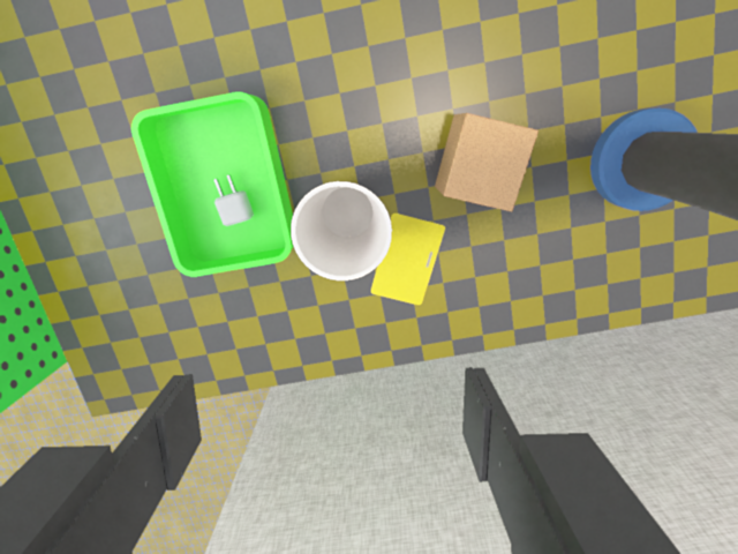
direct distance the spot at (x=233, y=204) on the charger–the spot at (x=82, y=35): 19.3 centimeters.
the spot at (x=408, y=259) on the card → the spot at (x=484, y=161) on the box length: 12.9 centimeters.
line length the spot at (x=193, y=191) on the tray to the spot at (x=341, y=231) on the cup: 14.7 centimeters.
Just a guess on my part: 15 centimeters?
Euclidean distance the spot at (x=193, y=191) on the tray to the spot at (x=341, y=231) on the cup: 14.7 centimeters.
